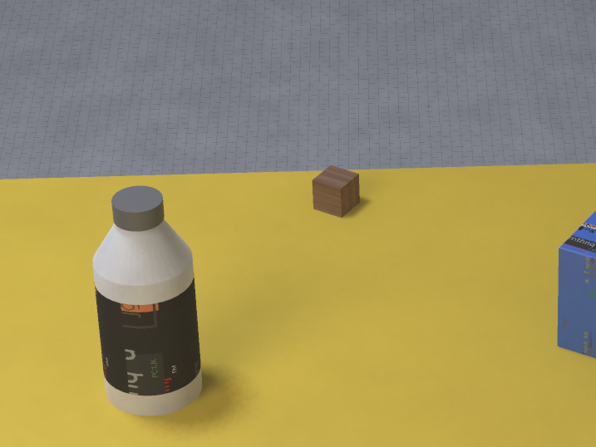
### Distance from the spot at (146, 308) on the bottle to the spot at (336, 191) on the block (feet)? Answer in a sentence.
The vector from the spot at (336, 191) on the block to the spot at (146, 308) on the bottle has a length of 0.8 ft.

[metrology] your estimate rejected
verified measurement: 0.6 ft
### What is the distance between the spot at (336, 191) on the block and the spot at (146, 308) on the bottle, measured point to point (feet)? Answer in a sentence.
The Euclidean distance from the spot at (336, 191) on the block to the spot at (146, 308) on the bottle measures 0.6 ft.

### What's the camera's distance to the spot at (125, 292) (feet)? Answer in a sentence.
The camera is separated from the spot at (125, 292) by 3.7 ft.

